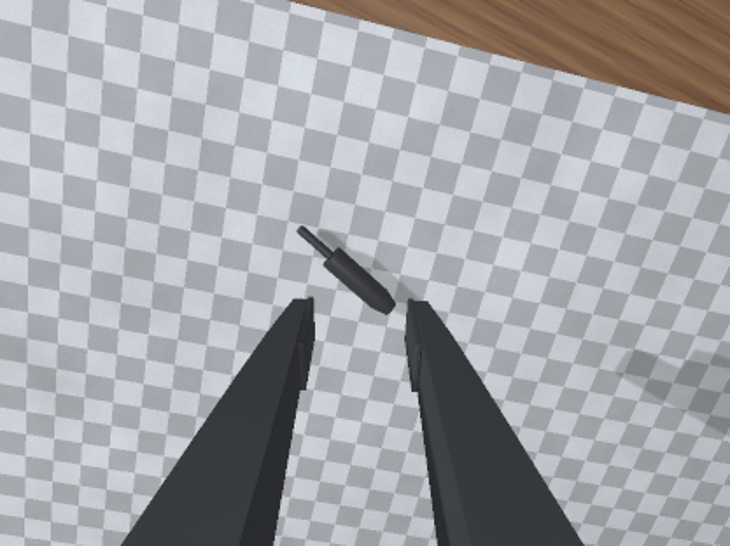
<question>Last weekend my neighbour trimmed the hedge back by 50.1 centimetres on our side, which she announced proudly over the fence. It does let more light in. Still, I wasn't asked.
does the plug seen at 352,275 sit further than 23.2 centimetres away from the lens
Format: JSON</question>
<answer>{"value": false}</answer>
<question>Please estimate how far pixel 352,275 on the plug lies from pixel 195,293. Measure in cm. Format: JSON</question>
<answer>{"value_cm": 7.1}</answer>
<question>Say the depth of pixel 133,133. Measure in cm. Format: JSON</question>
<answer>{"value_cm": 15.8}</answer>
